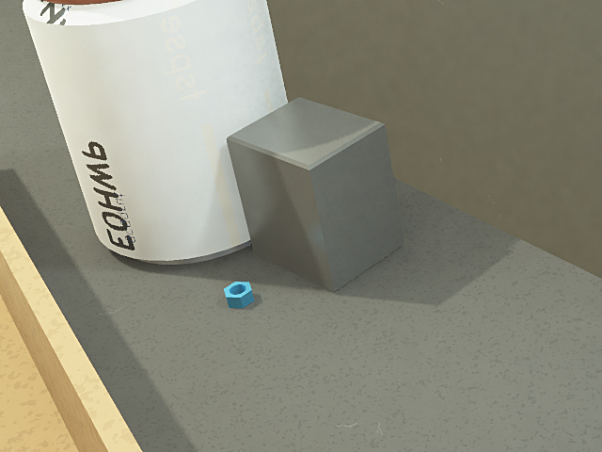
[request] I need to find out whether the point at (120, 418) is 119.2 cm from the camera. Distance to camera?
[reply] 25.6 cm.
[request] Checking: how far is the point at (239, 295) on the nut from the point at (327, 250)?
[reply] 3.7 cm.
